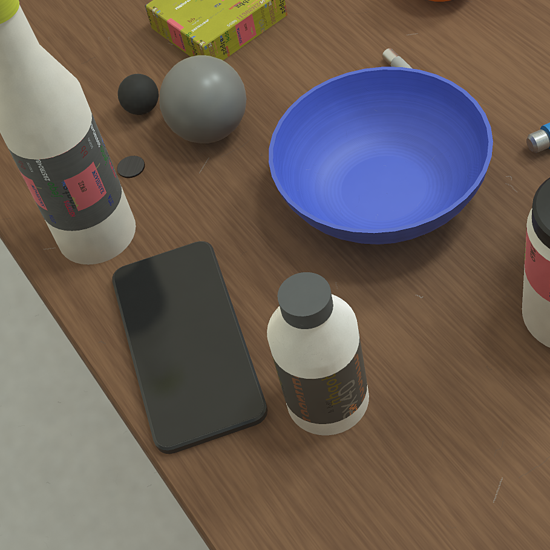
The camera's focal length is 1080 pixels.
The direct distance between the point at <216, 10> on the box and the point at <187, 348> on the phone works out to 0.32m.
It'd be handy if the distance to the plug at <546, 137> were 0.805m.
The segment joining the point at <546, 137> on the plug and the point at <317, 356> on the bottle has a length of 0.279m.
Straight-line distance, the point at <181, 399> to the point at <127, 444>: 0.747m.
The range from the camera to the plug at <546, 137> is 0.776m.
